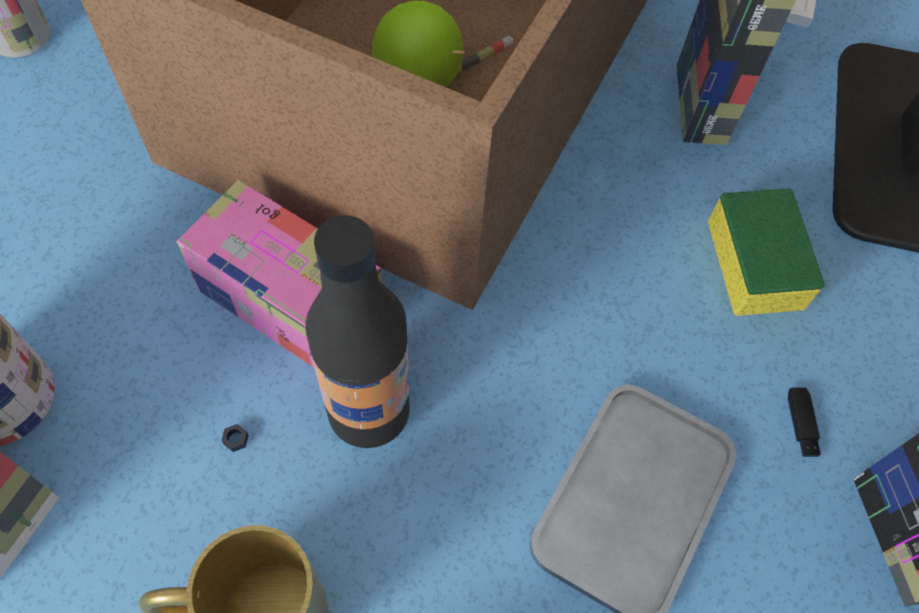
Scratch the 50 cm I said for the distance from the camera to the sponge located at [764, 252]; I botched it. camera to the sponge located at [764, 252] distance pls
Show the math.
Physical span ≈ 9.8 cm
Opposite edges: (748, 191), (782, 311)
Span in pixels = √((782 - 748)² + (311 - 191)²) = 125 px
Focal length ≈ 890 px
Depth = focal length × physical span / span in pixels = 890 × 9.8 / 125 = 69.8 cm
